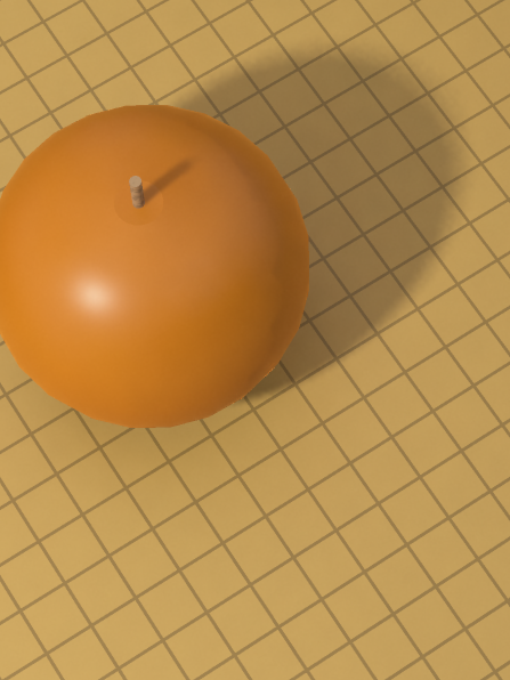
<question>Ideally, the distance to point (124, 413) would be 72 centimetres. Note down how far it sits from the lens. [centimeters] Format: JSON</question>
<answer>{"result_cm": 45.3}</answer>
